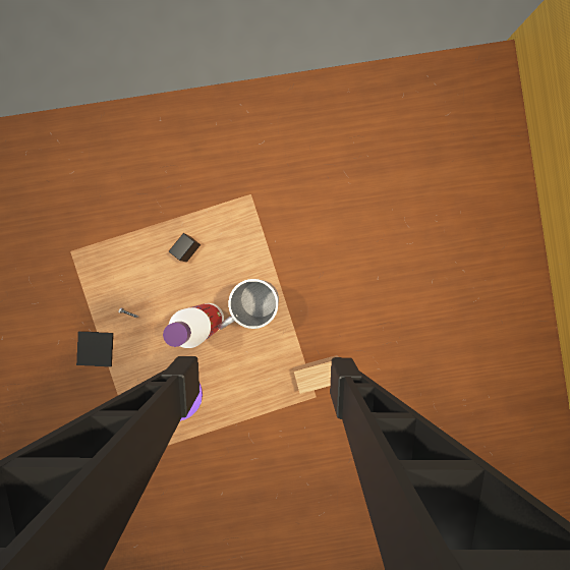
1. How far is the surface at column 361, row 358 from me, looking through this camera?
It's roughly 0.465 meters from the lens.
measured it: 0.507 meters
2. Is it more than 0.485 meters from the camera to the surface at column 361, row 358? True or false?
true
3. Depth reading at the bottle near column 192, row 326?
It's 0.369 meters away.
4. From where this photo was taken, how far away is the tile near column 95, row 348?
Depth: 0.496 meters.
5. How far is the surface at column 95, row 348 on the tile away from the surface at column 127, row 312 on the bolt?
I get 0.095 meters.
